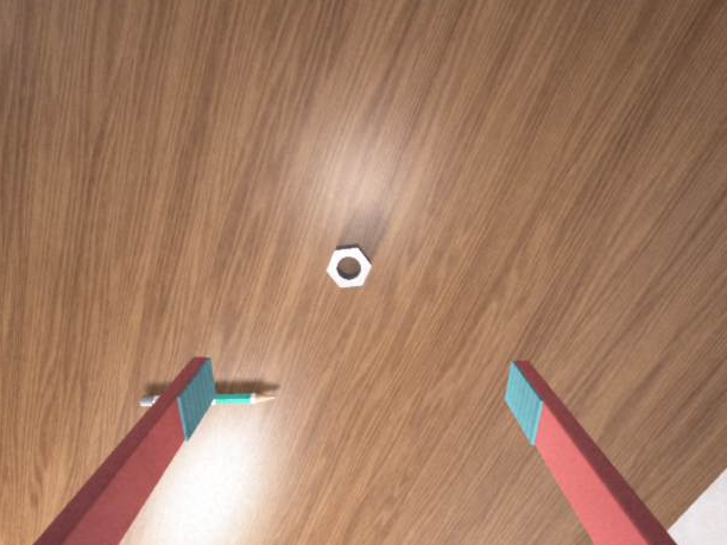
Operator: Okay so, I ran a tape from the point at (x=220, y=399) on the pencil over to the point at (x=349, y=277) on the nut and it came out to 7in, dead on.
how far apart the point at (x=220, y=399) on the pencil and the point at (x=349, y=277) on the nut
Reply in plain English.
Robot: Straight line: 7in.
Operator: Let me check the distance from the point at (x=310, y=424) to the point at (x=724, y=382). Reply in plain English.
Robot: I get 16.3in.
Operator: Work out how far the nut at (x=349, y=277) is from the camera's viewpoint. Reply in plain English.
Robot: It's 11.6in away.
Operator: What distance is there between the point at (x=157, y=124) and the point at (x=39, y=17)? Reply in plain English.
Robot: It comes to 3.8in.
